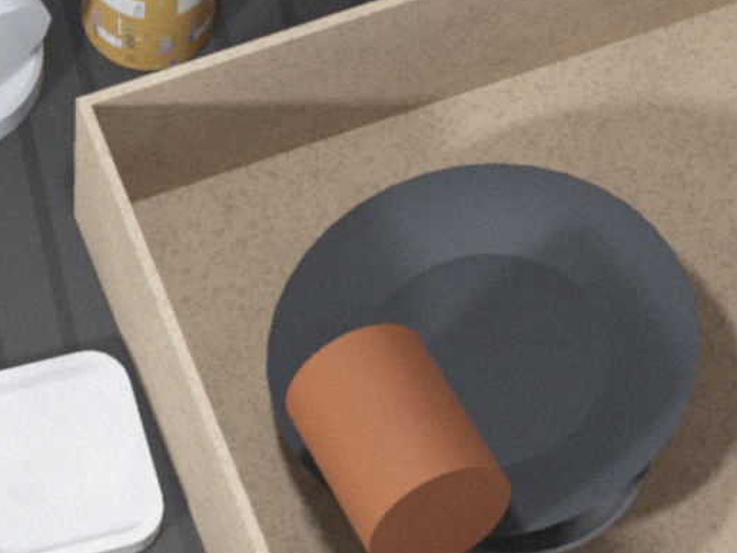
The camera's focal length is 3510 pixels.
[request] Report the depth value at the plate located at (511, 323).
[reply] 2.06 m
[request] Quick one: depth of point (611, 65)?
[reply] 2.21 m
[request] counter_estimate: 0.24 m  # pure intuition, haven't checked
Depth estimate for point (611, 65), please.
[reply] 2.21 m
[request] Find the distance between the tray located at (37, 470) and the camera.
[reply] 2.08 m
